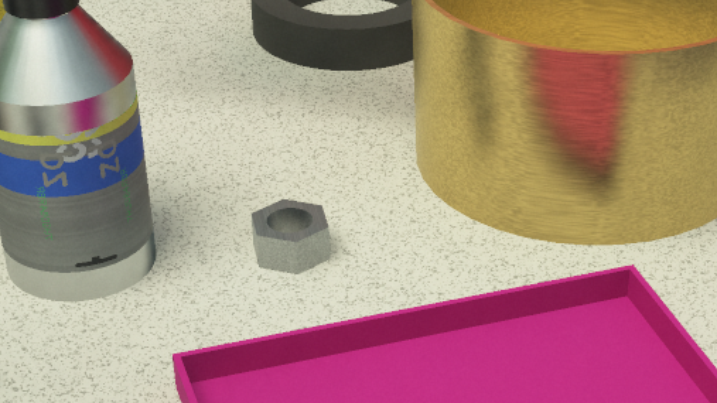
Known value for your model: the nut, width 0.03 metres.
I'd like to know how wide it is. 0.03 metres
